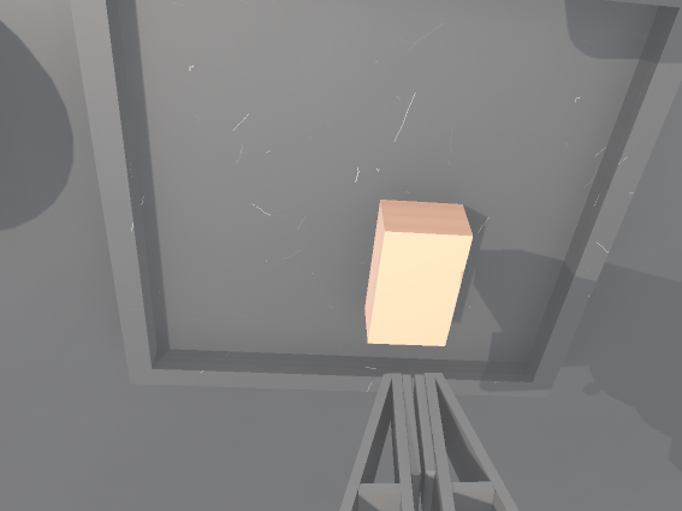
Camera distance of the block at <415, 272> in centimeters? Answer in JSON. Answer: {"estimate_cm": 16.5}
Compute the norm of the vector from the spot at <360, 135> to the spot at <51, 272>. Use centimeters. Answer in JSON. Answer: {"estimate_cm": 9.8}
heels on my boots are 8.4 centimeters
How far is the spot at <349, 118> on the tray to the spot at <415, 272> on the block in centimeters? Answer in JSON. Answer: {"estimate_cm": 4.2}
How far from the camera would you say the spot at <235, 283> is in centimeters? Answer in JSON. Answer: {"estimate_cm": 18.4}
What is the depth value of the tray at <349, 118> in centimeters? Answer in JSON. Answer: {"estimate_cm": 15.4}
